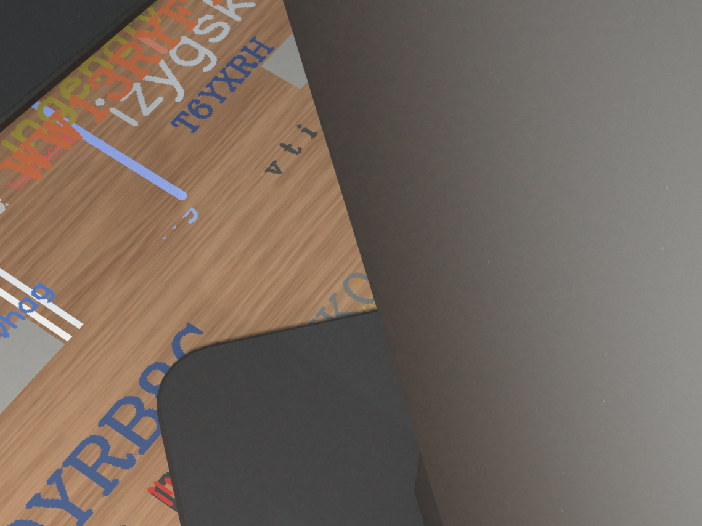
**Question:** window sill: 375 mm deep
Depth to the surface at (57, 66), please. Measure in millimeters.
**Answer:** 690

